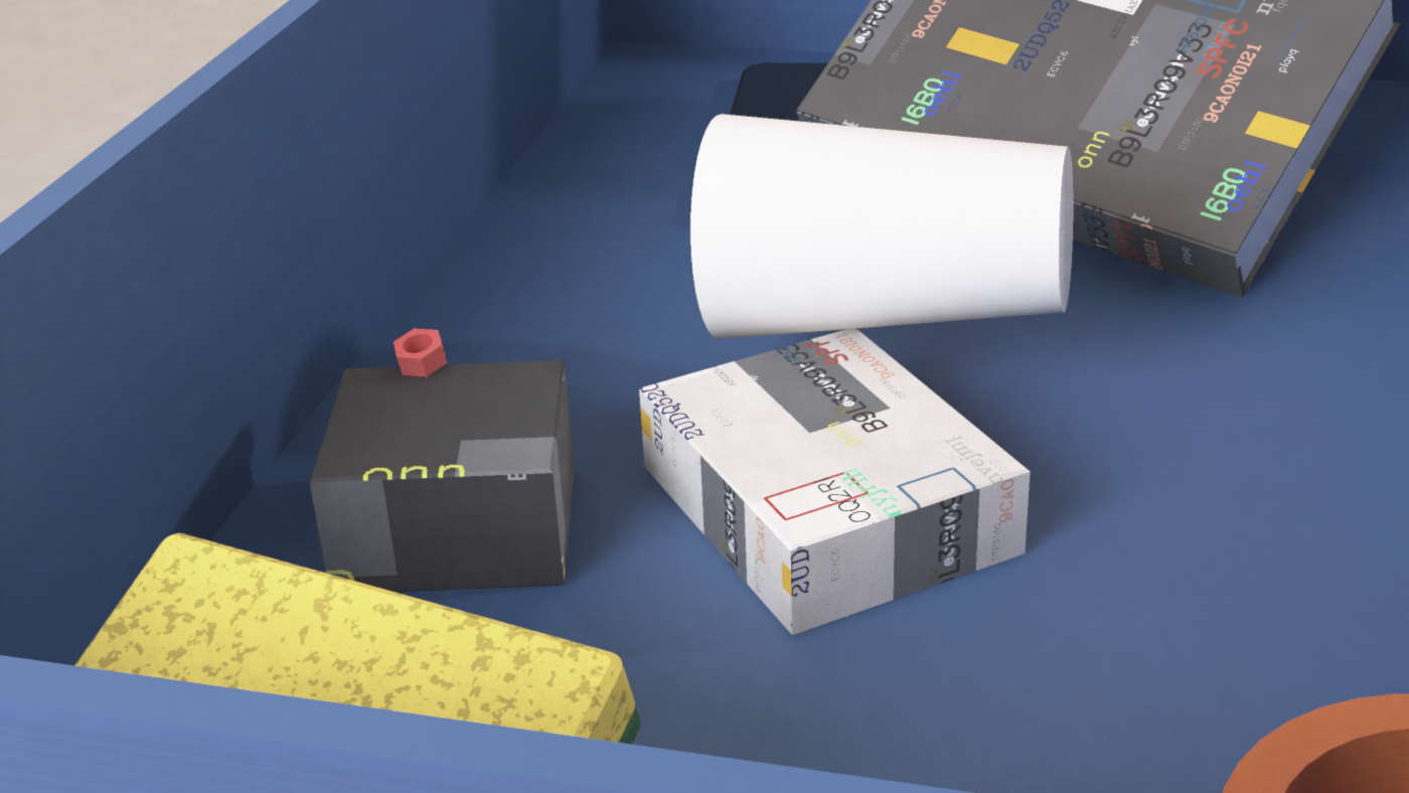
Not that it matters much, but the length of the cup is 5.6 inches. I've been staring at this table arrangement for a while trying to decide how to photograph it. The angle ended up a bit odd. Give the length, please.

I'll go with the given 5.6 inches.

